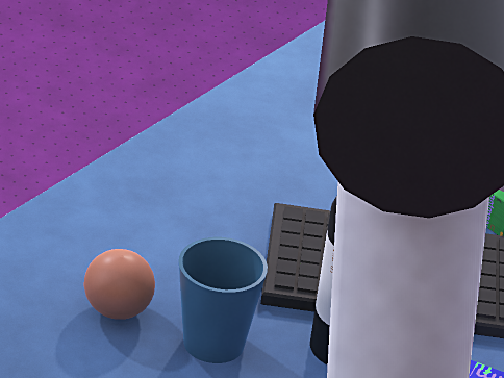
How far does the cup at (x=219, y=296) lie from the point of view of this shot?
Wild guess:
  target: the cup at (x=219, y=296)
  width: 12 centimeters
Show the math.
Actual size ≈ 5.9 cm
Endpoints: (181, 300), (257, 300)
Size in pixels = 257 − 181 = 76 px
Focal length ≈ 2110 px
Depth = focal length × actual size ÷ size in pixels = 2110 × 5.9 ÷ 76 = 163.8 cm
